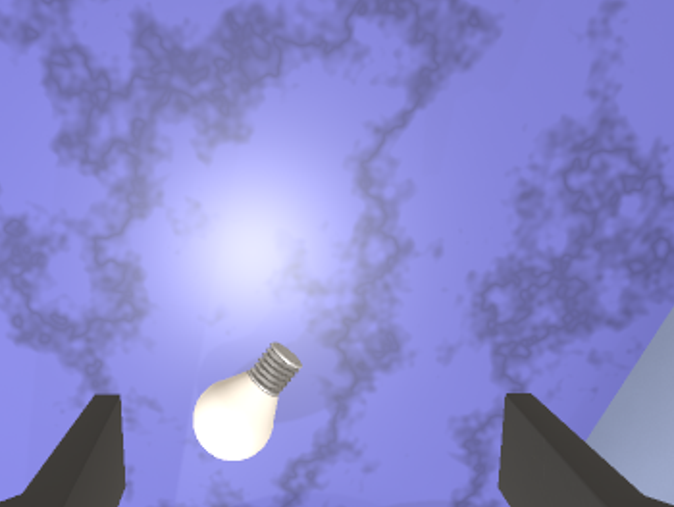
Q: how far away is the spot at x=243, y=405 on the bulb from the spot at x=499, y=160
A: Approximately 0.12 meters.
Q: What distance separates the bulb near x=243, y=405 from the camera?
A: Approximately 0.22 meters.
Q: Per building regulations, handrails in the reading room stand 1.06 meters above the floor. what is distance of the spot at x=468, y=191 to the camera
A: Approximately 0.25 meters.
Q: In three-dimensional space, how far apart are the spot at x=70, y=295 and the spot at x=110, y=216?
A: Approximately 0.03 meters.
